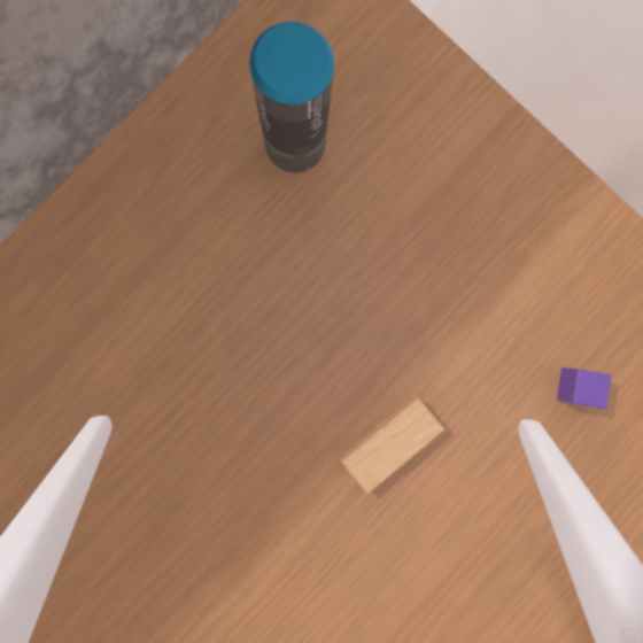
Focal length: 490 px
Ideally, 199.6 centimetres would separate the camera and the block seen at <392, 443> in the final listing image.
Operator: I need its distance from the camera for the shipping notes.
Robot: about 41.1 centimetres
